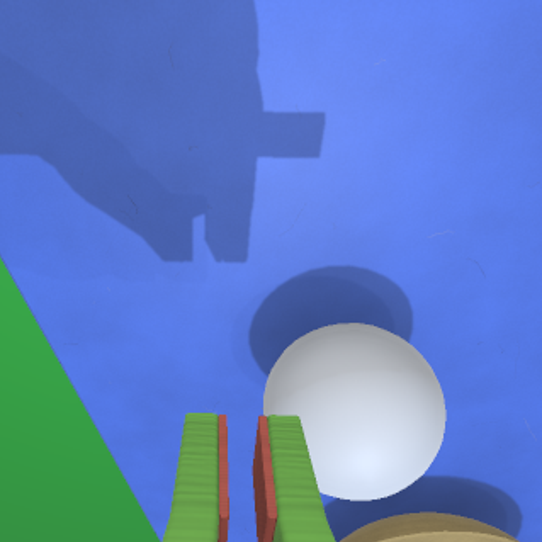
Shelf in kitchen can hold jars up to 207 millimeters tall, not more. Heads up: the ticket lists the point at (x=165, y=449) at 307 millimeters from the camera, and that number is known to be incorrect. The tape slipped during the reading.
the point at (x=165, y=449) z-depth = 251 millimeters
